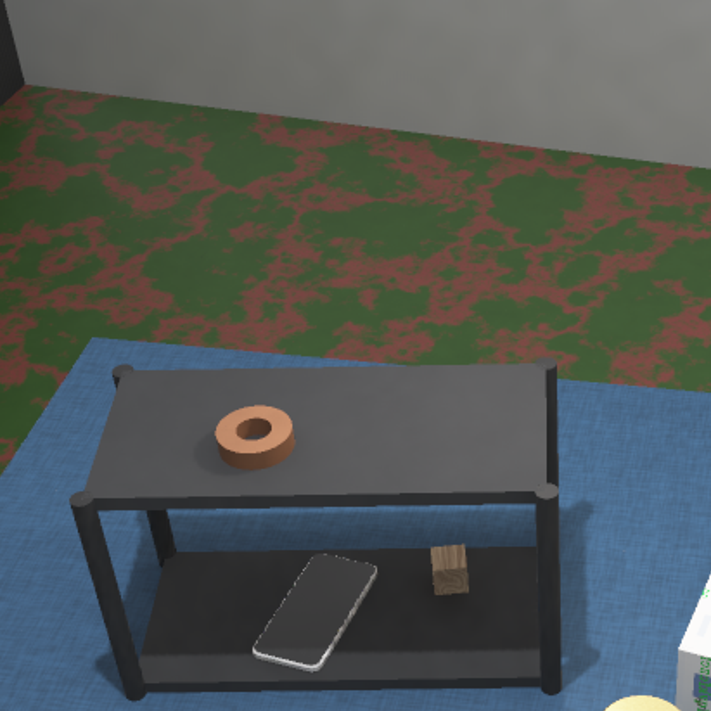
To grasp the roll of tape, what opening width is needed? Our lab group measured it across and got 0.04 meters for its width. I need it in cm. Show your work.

True size ≈ 4.0 cm (given)
Answer: 4.0 cm
